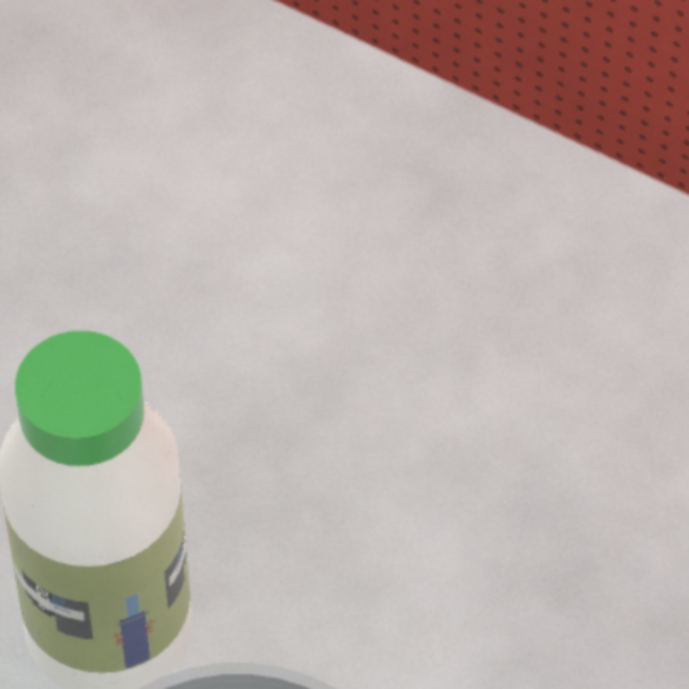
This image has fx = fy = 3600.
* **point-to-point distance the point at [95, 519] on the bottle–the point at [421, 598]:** 4.8 inches
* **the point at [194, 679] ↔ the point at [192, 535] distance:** 5.1 inches
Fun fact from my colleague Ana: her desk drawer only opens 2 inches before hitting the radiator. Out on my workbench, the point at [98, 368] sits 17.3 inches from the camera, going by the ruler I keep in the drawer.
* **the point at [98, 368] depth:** 17.3 inches
